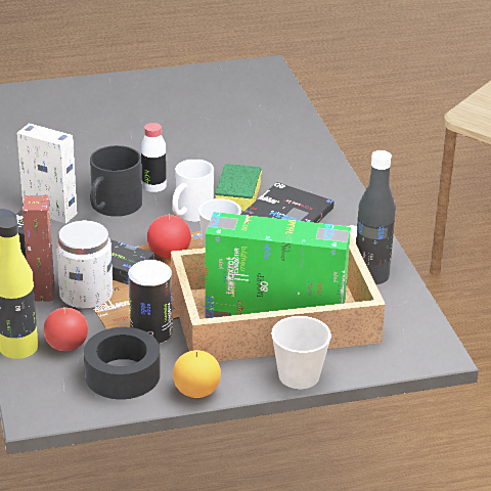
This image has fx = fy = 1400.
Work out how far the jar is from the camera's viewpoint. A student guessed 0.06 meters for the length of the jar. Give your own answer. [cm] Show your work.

True size ≈ 13.9 cm
Opposite edges: (82, 221), (86, 308)
Size in the image = √((86 - 82)² + (308 - 221)²) = 87 px
Distance = focal length × true size / size in the image = 1400 × 13.9 / 87 = 223.7 cm
